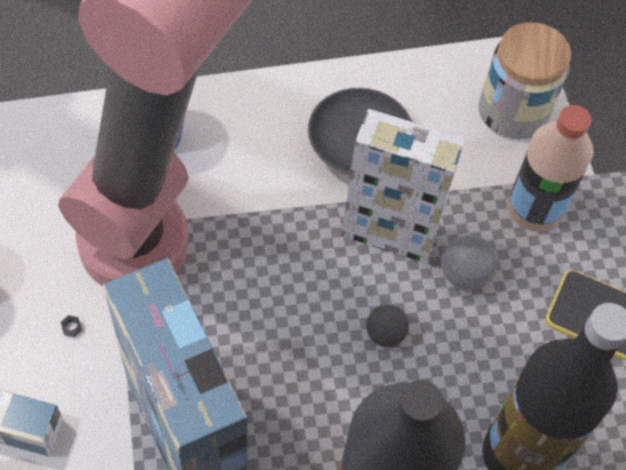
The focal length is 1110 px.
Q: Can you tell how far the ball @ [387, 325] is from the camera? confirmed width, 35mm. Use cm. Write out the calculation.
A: Physical size = 3.5 cm (given)
Edges: (372, 311), (401, 340)
Size in pixels = sqrt((401 - 372)^2 + (340 - 311)^2) = 41 px
Depth = focal length * physical size / size in pixels = 1110 * 3.5 / 41 = 94.8 cm
